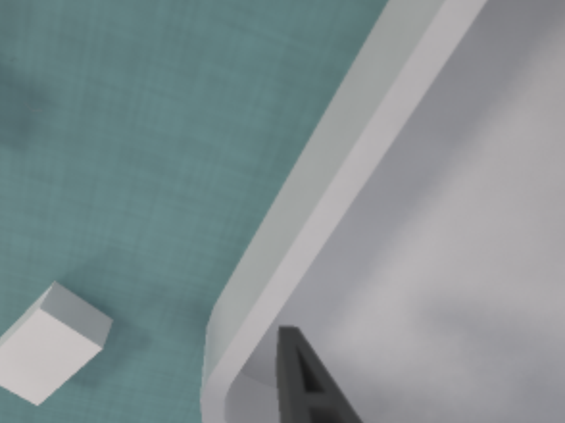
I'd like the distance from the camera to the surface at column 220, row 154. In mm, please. The depth is 136 millimeters.
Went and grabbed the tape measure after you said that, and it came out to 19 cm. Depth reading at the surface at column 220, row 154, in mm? It's 190 millimeters.
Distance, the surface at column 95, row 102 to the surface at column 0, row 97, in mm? I get 37 millimeters.
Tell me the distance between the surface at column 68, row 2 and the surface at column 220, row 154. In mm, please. Straight line: 79 millimeters.
